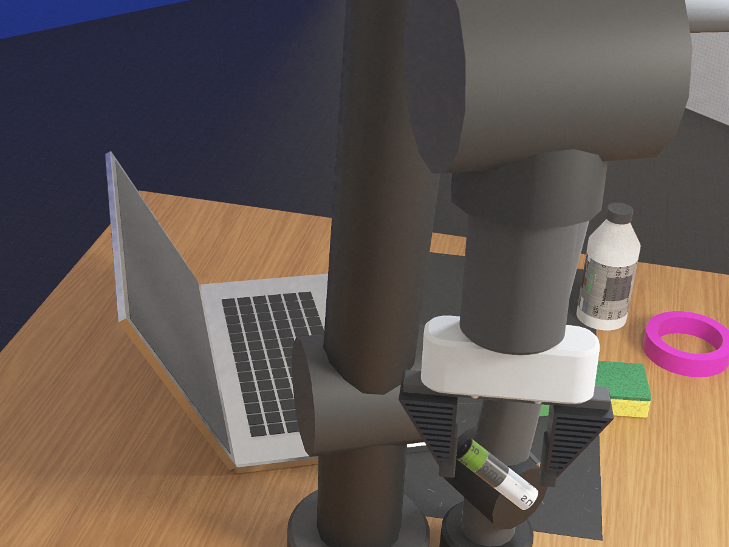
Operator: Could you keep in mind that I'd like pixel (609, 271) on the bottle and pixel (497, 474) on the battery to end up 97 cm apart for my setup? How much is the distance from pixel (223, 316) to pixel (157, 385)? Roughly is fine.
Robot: 14 cm
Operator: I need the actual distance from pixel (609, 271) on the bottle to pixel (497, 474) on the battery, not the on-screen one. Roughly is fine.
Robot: 75 cm
